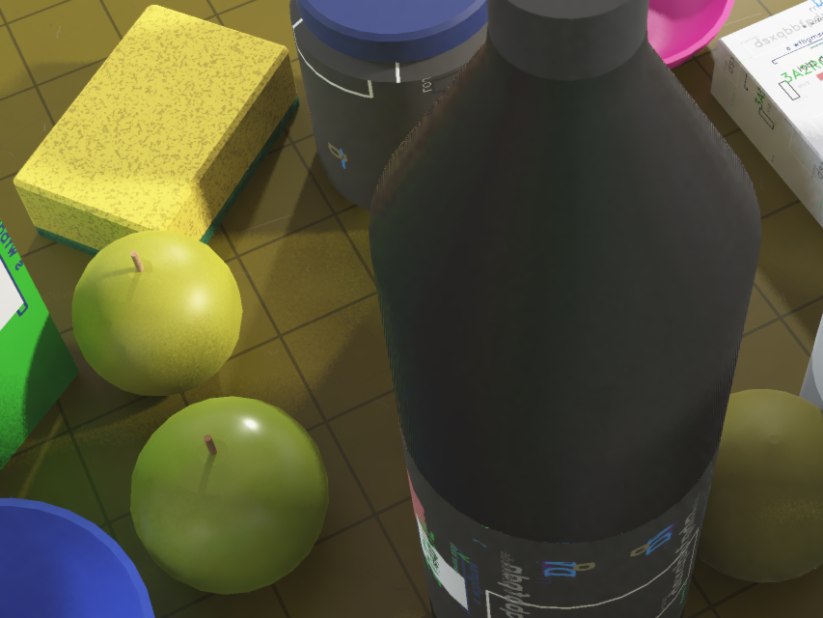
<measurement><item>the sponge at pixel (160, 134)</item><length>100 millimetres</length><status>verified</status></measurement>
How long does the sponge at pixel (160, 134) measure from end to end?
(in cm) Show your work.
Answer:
True size = 10.0 cm (from the question)
Answer: 10.0 cm
